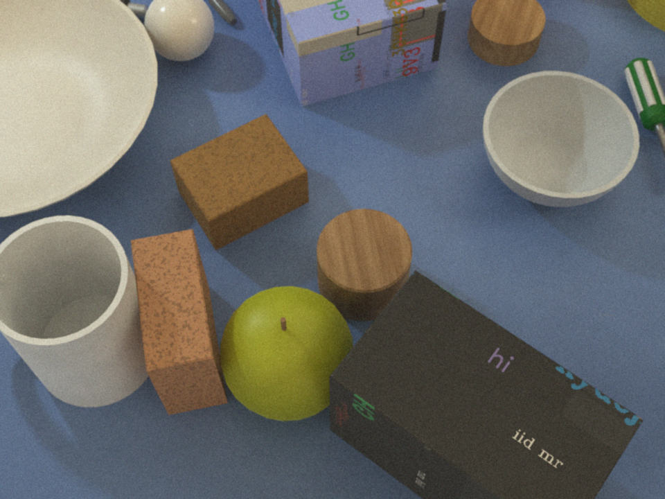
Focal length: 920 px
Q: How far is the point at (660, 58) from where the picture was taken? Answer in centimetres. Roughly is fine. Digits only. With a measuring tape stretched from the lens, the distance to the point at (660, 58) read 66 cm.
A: 66
